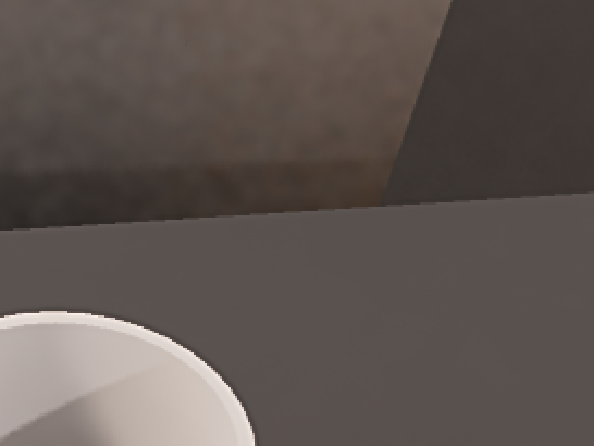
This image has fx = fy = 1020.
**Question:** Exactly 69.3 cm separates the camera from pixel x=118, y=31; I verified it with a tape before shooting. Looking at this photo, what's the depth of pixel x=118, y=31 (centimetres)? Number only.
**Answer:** 69.3

